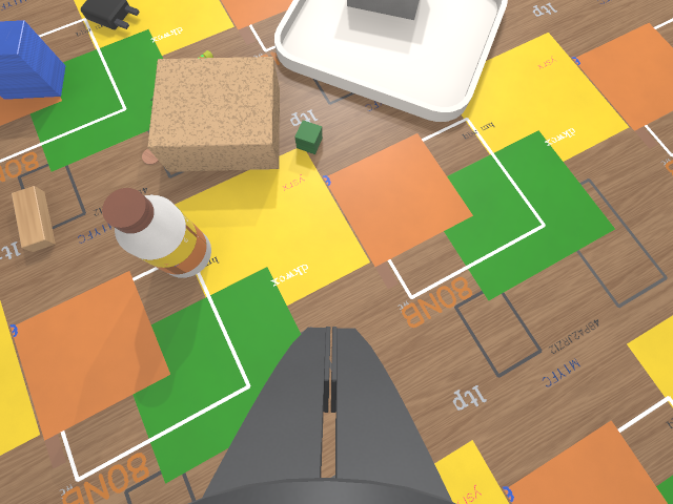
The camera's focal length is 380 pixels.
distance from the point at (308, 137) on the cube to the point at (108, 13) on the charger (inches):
11.2
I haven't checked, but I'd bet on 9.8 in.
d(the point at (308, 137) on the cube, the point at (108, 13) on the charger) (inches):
11.2
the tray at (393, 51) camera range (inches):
17.4
